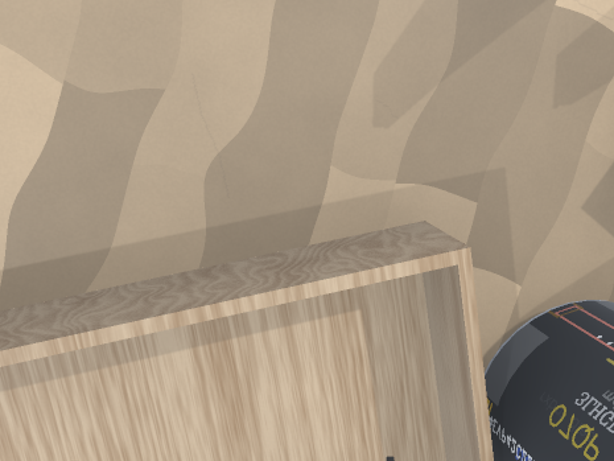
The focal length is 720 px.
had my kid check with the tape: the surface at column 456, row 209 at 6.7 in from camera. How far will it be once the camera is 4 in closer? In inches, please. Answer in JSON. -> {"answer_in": 2.7}
